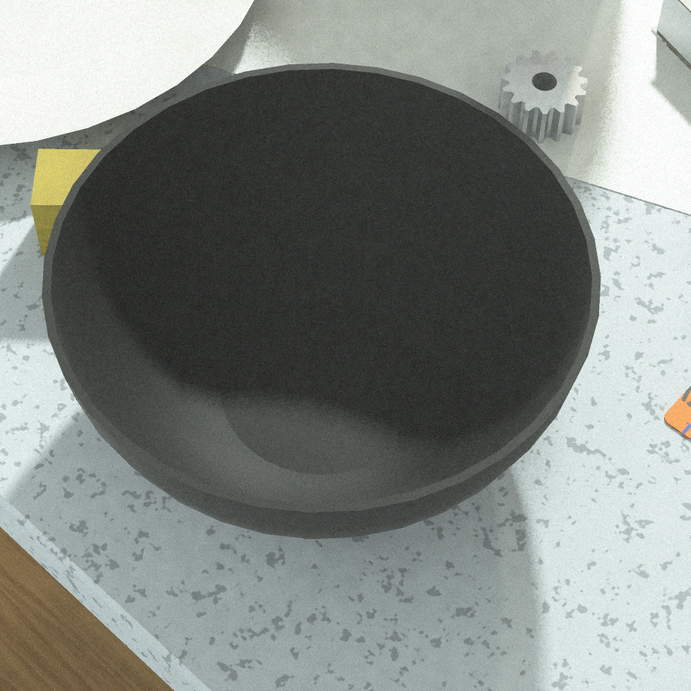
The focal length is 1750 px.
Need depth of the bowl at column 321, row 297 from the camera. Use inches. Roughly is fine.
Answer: 27 inches
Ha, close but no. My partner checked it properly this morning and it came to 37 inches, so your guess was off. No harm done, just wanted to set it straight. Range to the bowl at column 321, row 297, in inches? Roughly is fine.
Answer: 37 inches
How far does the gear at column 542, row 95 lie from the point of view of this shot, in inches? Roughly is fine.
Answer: 39 inches
